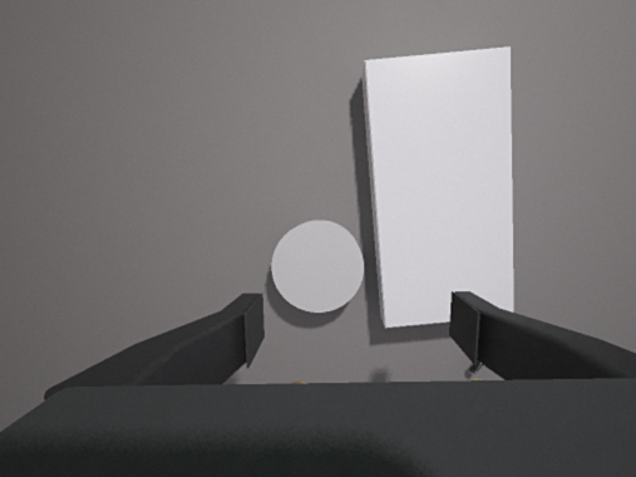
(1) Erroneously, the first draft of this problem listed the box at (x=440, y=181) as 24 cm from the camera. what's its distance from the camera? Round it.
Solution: 20 cm, roughly.
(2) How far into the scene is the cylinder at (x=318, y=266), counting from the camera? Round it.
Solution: The depth is 21 cm.
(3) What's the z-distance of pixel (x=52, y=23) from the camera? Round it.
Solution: Maybe 23 cm.
